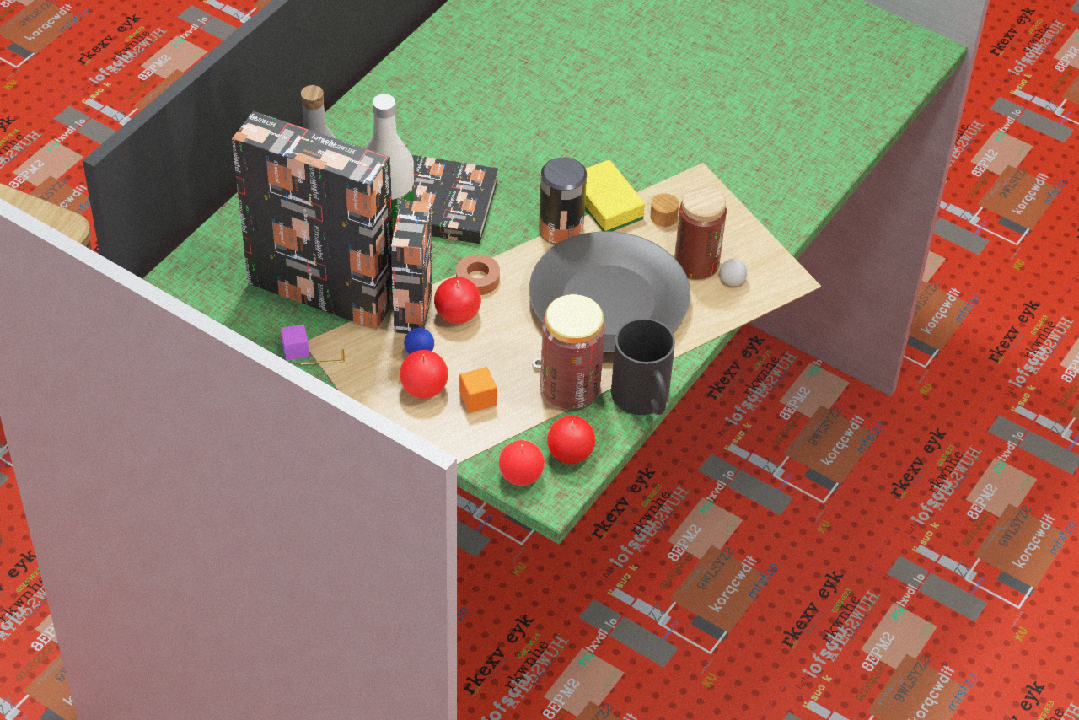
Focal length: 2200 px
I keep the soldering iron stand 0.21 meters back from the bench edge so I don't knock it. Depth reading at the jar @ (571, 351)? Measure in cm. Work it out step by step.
True span ≈ 8.1 cm
Opposite edges: (541, 349), (602, 354)
Apparent span = √((602 - 541)² + (354 - 349)²) = 61 px
Depth = focal length × true span / apparent span = 2200 × 8.1 / 61 = 292.1 cm
